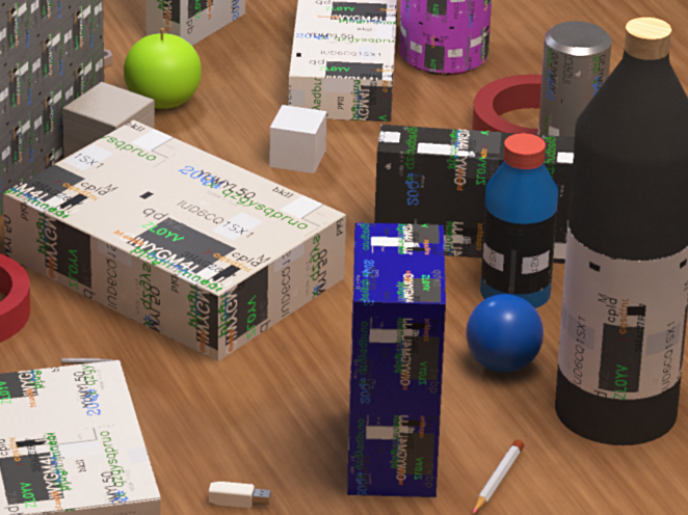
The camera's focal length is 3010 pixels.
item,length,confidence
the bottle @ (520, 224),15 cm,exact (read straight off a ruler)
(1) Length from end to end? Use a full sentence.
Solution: The true length of the bottle @ (520, 224), not its pixel size, is 15 cm.
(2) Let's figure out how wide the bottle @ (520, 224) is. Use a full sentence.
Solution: Width-wise, the bottle @ (520, 224) comes in at 6 cm.
